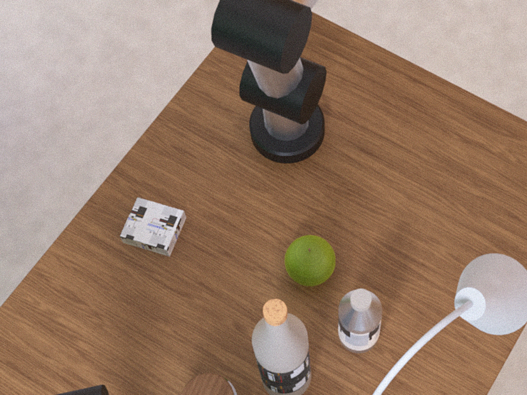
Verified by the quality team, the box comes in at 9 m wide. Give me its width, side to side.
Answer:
9 m can't be right. It looks like about 9 cm.
